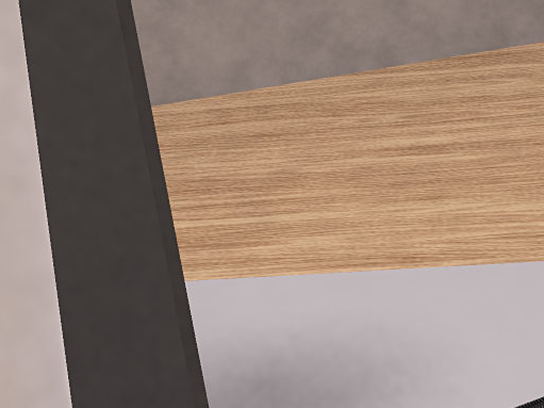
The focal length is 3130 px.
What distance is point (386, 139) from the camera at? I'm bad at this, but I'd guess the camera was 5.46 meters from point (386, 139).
That's 5.05 meters.
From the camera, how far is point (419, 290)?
2.35 meters or so.
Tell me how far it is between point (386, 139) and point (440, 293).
Roughly 2.72 meters in a straight line.
